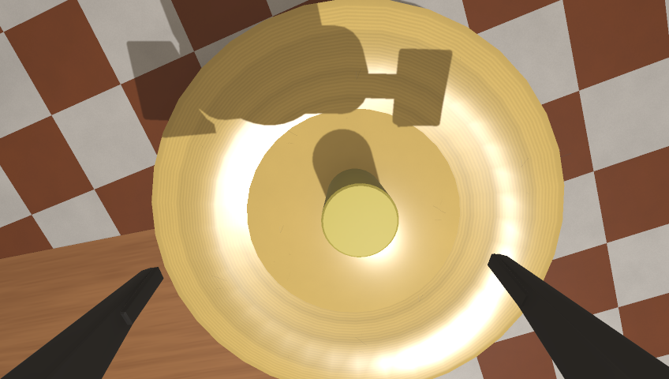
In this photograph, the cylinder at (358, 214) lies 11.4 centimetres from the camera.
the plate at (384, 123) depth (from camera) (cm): 15.4
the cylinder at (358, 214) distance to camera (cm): 11.4
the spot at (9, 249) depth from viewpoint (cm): 18.2
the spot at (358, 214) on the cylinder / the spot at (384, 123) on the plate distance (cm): 6.6
